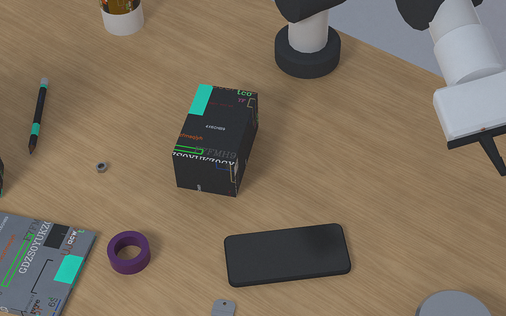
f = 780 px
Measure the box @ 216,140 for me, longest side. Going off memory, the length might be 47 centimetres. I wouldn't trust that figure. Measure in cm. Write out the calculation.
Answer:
Depth: about 97.9 cm
Endpoints: (199, 191), (231, 88)
Span in pixels = sqrt((231 - 199)^2 + (191 - 88)^2) = 108 px
Real span = depth * span in pixels / focal length = 97.9 * 108 / 780 = 13.6 cm
